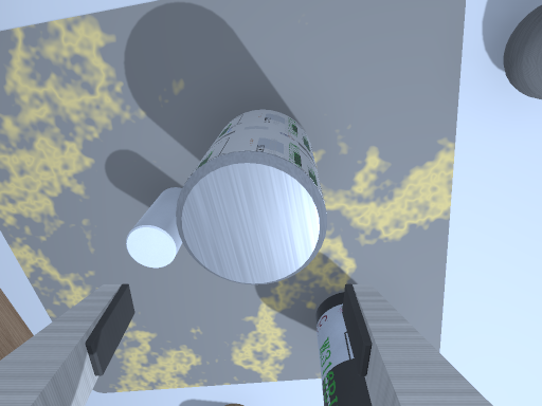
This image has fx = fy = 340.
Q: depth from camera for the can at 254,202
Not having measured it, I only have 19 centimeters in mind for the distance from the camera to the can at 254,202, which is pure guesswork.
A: Looks like 15.7 centimeters.
